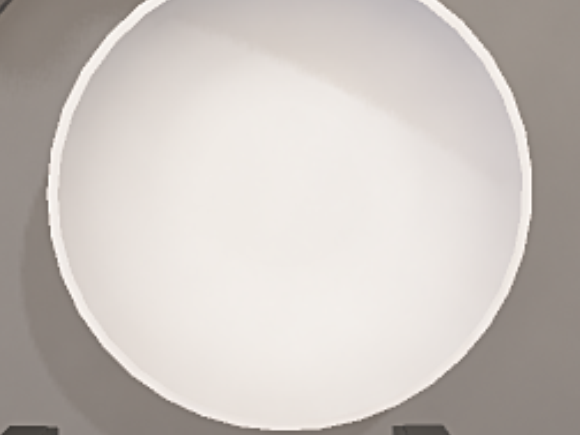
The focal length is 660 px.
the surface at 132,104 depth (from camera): 210 millimetres
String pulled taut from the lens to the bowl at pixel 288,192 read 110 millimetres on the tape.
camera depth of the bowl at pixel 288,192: 110 millimetres
